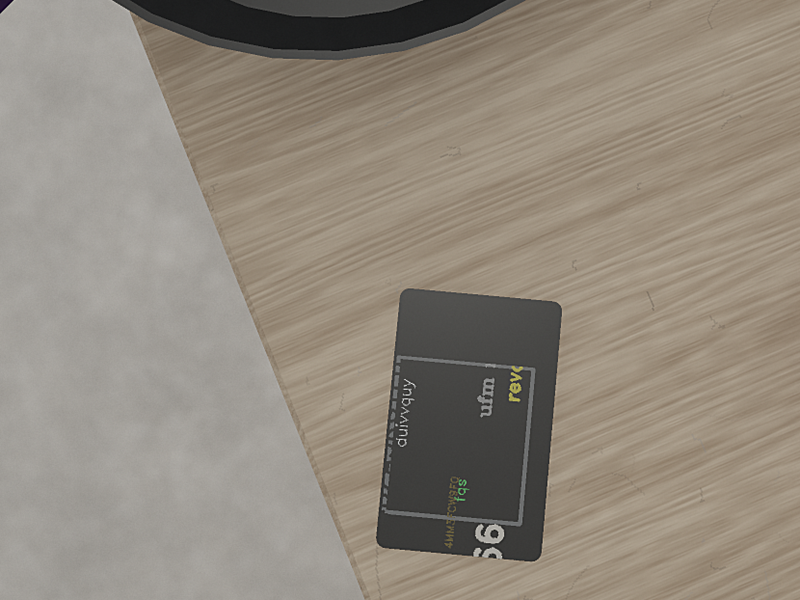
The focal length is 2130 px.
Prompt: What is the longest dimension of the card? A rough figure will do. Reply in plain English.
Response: 9 centimetres.

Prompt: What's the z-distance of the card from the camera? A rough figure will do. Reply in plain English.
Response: Roughly 70 centimetres from the viewpoint.

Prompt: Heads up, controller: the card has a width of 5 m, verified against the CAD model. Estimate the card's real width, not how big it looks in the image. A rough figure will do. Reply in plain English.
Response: I think there's been a mix-up: it looks like 5 centimetres, not 5 m.

